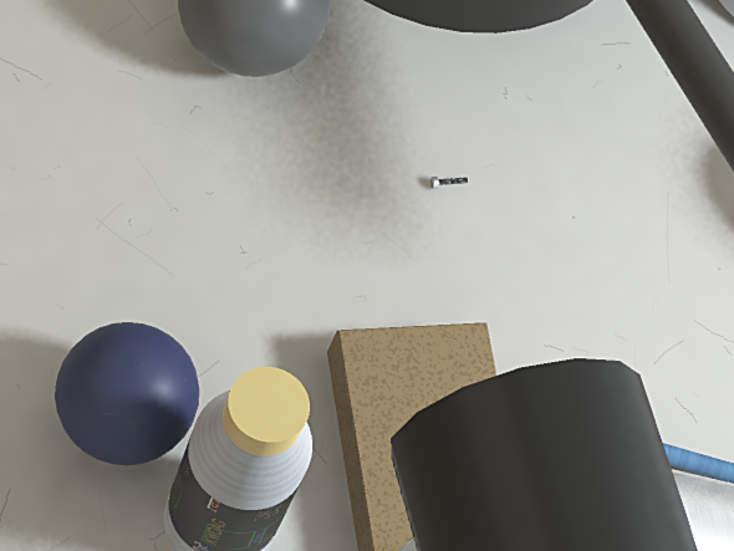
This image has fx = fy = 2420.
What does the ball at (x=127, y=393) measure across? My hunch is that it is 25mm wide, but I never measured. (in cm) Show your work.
Distance from the camera ≈ 94.8 cm
Endpoints: (76, 444), (178, 342)
Apparent size = √((178 - 76)² + (444 - 342)²) = 144 px
Physical size = distance from the camera × apparent size / focal length = 94.8 × 144 / 2420 = 5.6 cm
